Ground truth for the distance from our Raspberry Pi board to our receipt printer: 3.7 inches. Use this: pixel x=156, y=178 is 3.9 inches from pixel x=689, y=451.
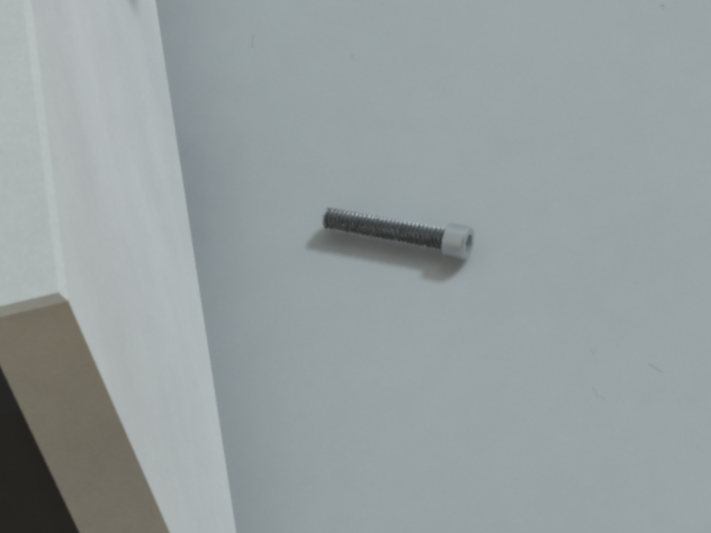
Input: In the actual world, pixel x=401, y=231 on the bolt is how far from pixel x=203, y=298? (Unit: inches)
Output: 1.5 inches
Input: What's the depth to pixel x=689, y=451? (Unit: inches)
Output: That's 24.1 inches.
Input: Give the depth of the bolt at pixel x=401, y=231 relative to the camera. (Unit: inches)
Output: It's 25.3 inches away.
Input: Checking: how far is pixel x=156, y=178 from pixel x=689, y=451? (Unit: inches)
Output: It comes to 3.9 inches.
